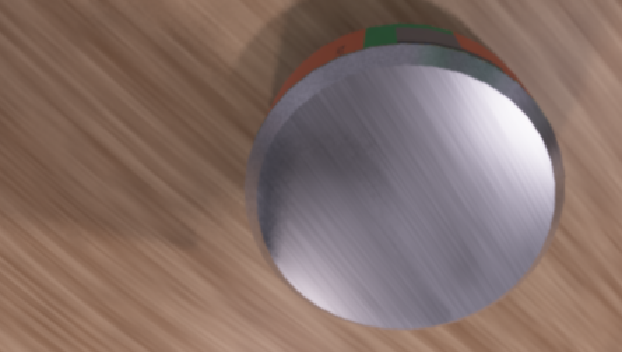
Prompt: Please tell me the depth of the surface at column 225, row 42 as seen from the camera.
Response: Approx. 169 millimeters

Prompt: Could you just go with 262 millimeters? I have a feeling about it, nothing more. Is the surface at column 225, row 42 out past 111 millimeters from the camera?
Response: Yes

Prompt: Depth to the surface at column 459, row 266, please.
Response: Approx. 152 millimeters

